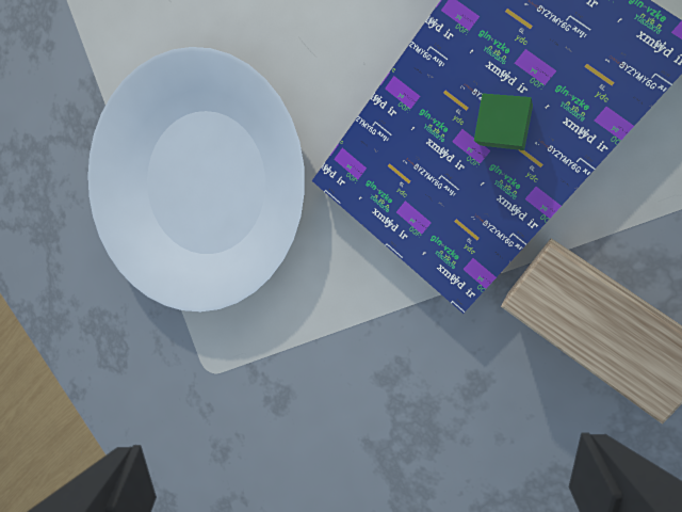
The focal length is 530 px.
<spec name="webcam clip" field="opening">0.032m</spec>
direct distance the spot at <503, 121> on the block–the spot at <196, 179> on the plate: 0.23m
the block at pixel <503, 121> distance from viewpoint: 0.278m
